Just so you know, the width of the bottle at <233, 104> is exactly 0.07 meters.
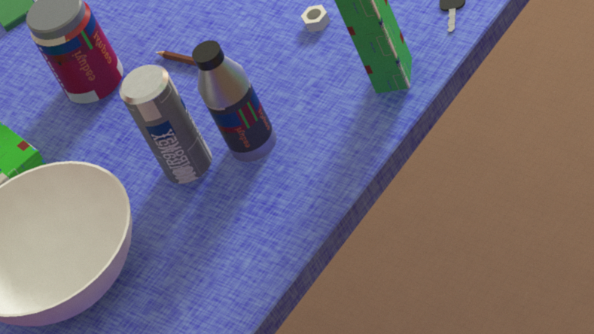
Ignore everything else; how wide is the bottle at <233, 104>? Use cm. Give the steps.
Real size = 7.0 cm (from the question)
There's nothing to calculate: the width is 7.0 cm.
